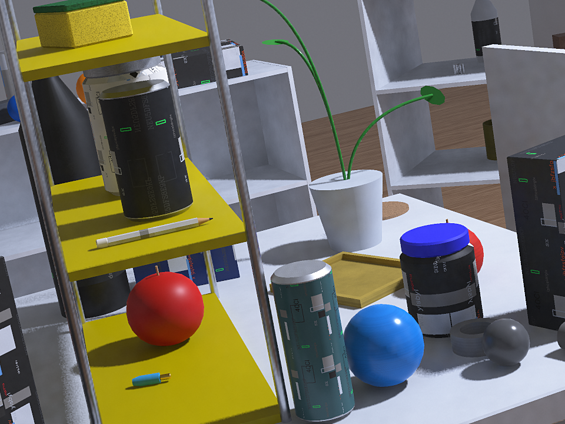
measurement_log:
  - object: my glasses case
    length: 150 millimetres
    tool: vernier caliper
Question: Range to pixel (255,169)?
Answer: Around 2736 millimetres

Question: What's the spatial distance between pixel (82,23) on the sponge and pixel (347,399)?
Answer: Around 407 millimetres

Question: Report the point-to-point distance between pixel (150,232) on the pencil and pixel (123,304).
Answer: Around 433 millimetres

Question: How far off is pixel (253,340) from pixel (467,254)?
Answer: Around 253 millimetres

